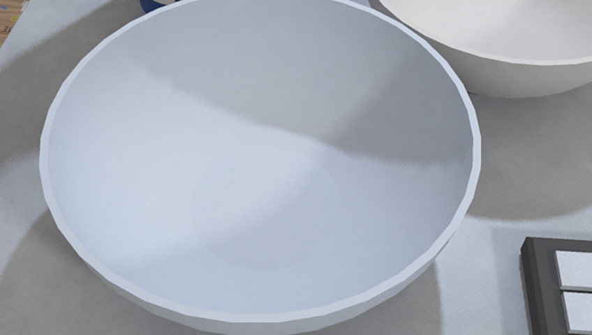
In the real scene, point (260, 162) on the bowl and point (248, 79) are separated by 4.3 cm, point to point.
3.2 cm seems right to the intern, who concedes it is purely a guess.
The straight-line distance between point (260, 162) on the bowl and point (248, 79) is 4.3 cm.
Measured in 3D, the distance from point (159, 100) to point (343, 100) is 8.7 cm.
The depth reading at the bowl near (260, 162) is 33.5 cm.
